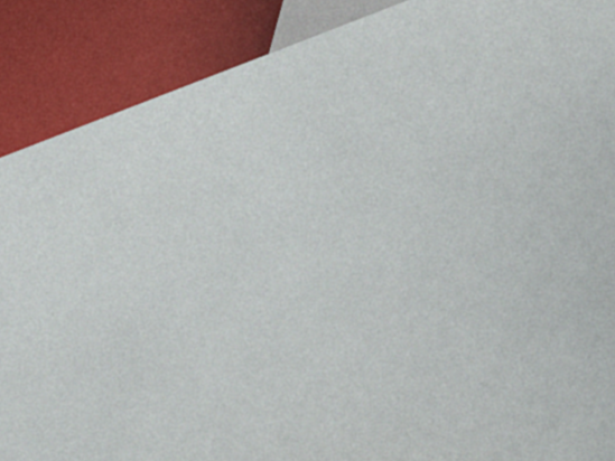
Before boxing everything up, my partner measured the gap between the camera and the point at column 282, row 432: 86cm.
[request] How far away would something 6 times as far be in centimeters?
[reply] 516
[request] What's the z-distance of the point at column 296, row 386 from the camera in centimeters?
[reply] 86.1
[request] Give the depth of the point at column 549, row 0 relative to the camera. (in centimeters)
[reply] 86.9
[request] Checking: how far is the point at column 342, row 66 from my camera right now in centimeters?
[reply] 86.9
